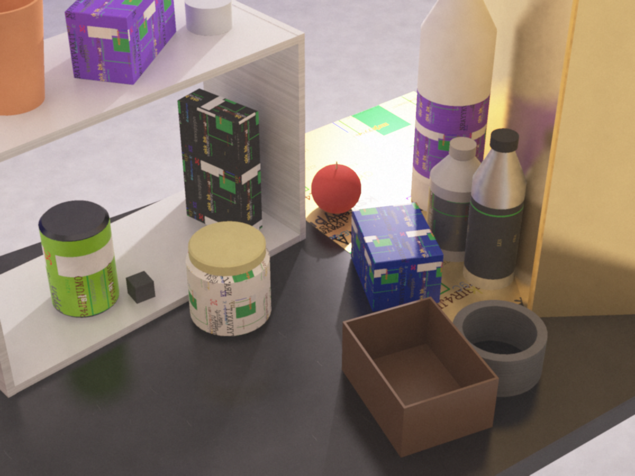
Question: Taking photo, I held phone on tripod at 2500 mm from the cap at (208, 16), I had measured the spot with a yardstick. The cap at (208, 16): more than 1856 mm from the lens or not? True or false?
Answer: true

